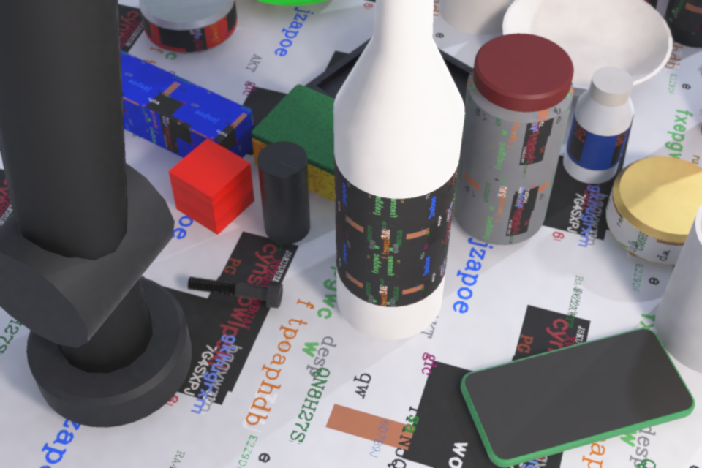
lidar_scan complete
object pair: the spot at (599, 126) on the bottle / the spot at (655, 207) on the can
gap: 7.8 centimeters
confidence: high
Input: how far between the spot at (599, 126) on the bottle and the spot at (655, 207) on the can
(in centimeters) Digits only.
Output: 7.8
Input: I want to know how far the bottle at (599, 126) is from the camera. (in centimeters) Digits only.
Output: 80.3
